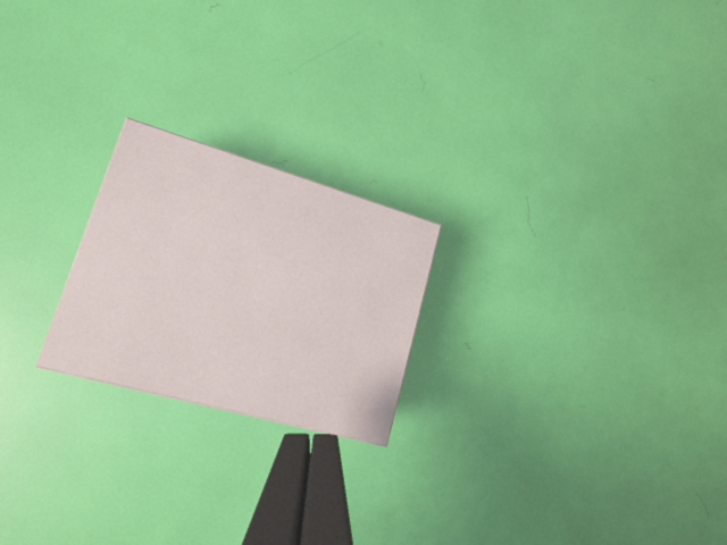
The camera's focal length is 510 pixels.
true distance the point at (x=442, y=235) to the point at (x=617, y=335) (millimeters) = 102
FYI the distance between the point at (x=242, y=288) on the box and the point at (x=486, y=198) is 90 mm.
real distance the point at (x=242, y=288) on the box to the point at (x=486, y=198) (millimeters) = 90
